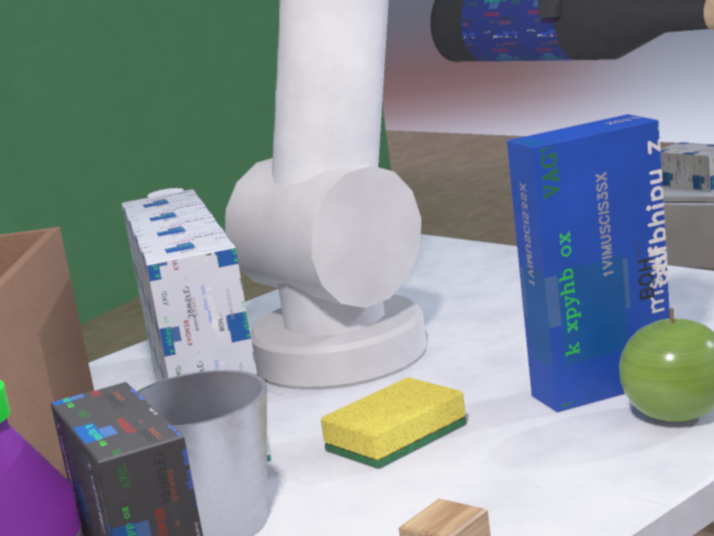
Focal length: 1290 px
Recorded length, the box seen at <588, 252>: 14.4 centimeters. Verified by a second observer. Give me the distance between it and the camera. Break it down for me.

Real size ≈ 14.4 cm, as given
Endpoints: (581, 124), (608, 398)
Size in the image = sqrt((608 - 581)^2 + (398 - 124)^2) = 275 px
Depth = focal length * real size / size in the image = 1290 * 14.4 / 275 = 67.5 cm
